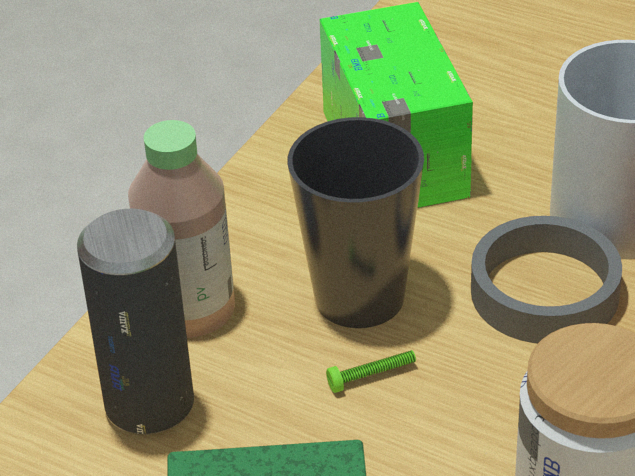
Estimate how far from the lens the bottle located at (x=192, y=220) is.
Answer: 1.002 m
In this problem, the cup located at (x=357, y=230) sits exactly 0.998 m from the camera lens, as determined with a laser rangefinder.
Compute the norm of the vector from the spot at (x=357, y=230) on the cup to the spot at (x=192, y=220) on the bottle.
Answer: 0.096 m
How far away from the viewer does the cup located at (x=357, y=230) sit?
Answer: 0.998 m
